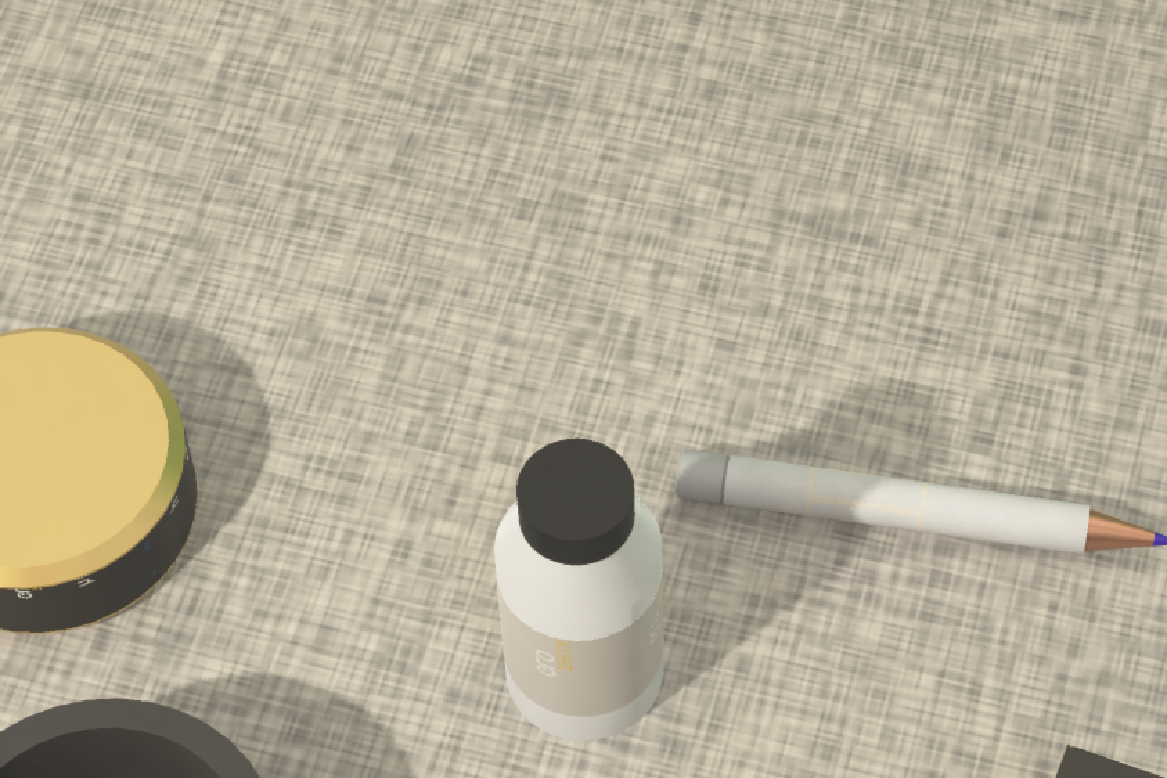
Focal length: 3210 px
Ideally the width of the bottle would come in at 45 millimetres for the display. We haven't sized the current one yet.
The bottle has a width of 43 millimetres.
